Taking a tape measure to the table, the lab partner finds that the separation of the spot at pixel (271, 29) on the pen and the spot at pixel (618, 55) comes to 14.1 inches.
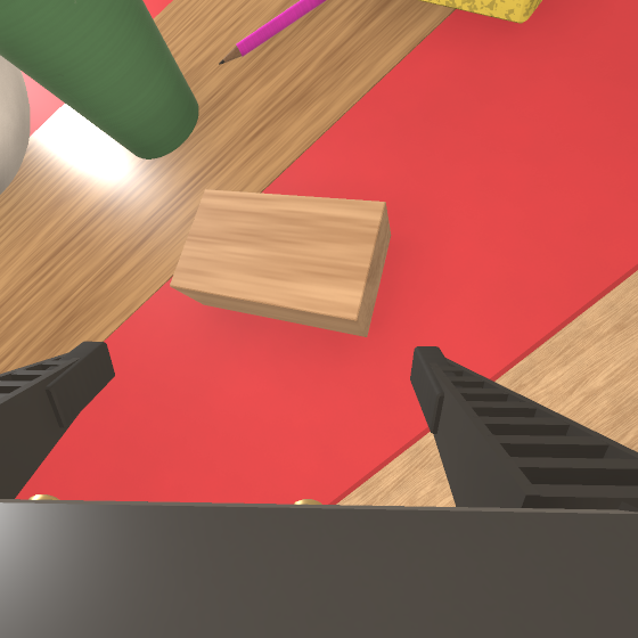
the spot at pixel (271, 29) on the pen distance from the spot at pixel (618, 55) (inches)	14.1
